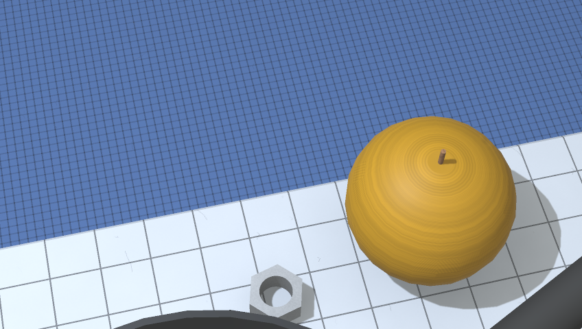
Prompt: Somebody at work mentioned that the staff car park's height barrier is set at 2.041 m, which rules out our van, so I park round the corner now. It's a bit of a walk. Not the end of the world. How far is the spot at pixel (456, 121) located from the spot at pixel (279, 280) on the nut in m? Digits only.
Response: 0.119

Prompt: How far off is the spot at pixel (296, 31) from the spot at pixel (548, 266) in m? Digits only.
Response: 1.045

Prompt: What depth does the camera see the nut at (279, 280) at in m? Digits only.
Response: 0.567

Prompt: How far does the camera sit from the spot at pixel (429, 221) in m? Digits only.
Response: 0.516

